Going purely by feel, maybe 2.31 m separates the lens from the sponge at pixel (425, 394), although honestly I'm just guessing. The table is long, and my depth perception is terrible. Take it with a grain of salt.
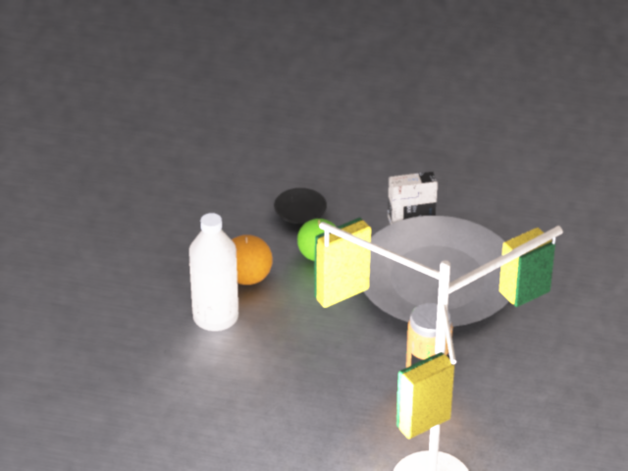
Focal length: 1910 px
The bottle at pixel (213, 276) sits 2.81 m from the camera.
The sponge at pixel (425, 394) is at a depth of 2.35 m.
